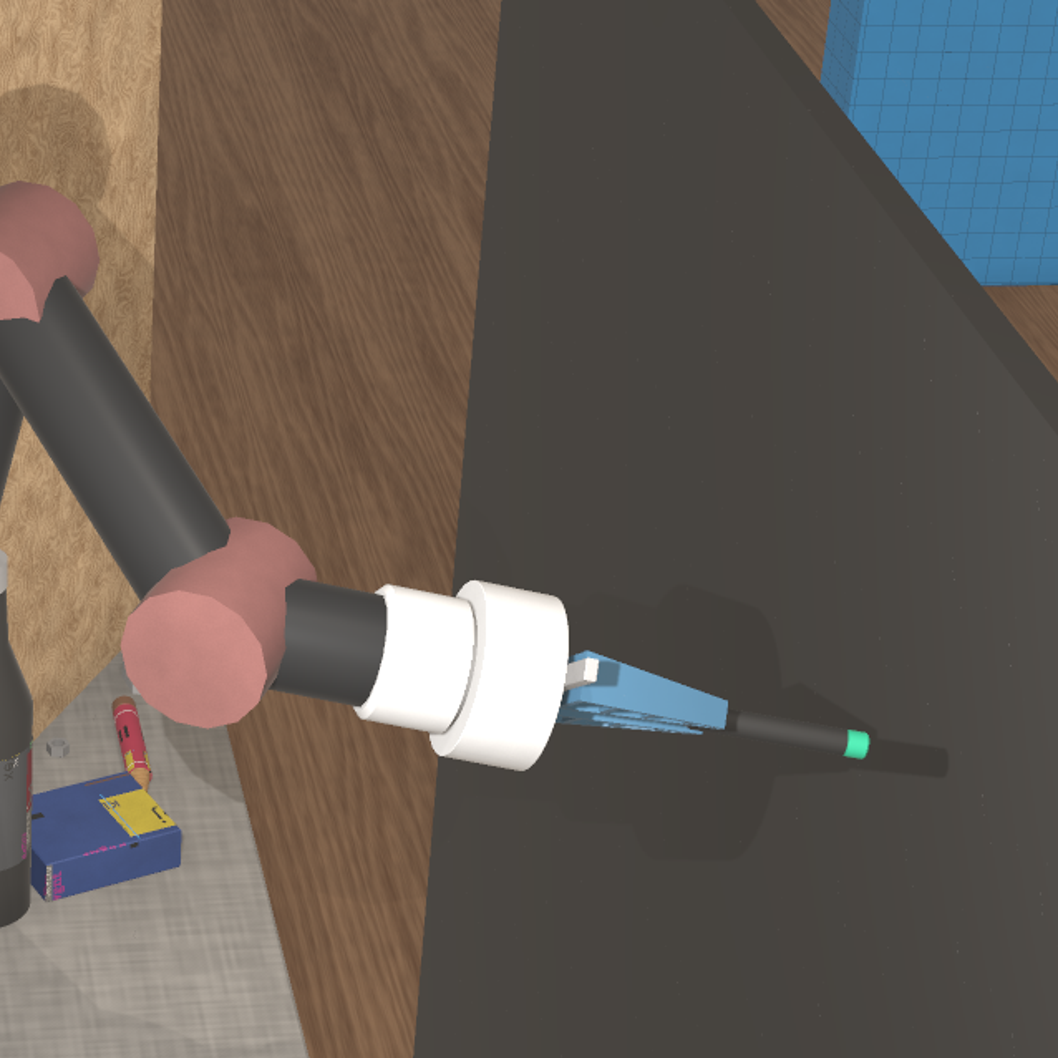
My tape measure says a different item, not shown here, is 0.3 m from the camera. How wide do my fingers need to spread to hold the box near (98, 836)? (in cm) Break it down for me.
Distance ≈ 196.4 cm
Opposite edges: (32, 850), (167, 815)
Size in pixels = √((167 - 32)² + (850 - 815)²) = 139 px
Focal length ≈ 3300 px
Physical size = distance × size in pixels / focal length = 196.4 × 139 / 3300 = 8.3 cm
